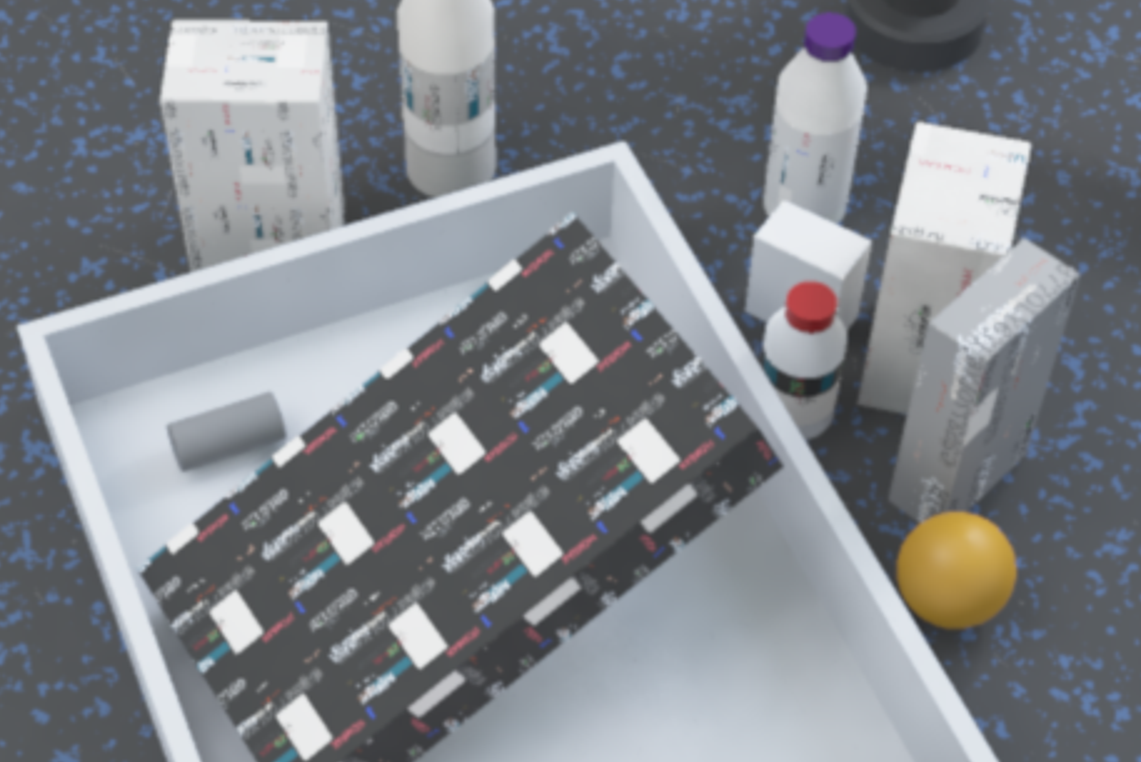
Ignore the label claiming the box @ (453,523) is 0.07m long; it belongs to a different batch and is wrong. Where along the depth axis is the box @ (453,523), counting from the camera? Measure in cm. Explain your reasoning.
Actual size: about 31.9 cm
Endpoints: (223, 704), (681, 337)
Size in the image = sqrt((681 - 223)^2 + (704 - 337)^2) = 587 px
Focal length: about 2290 px
Distance from the camera = focal length * actual size / size in the image = 2290 * 31.9 / 587 = 124.4 cm
